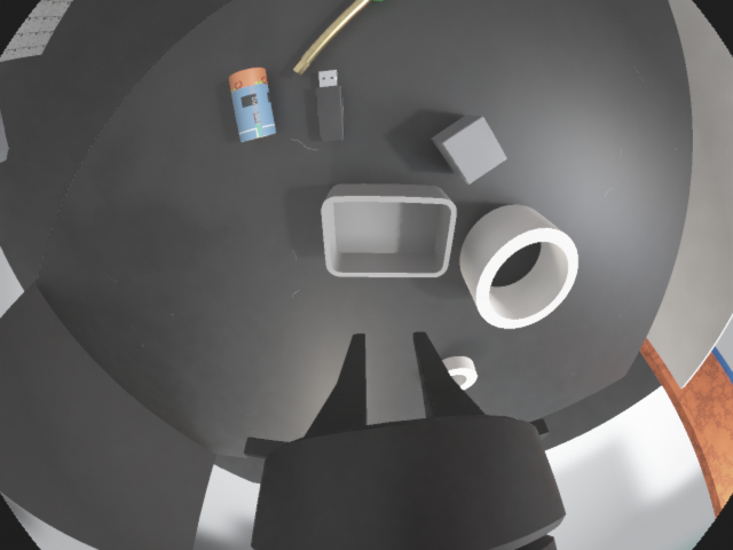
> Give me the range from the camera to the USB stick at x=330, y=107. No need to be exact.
Approx. 6 inches
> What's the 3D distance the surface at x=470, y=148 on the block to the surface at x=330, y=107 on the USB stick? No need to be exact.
Approx. 4 inches
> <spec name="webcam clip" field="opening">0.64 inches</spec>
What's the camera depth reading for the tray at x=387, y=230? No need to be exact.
Approx. 8 inches
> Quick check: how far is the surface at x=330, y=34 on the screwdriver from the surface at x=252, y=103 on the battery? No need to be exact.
Approx. 3 inches
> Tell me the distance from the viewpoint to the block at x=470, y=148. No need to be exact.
Approx. 6 inches
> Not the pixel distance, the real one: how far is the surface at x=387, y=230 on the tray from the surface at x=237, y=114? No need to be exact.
Approx. 6 inches
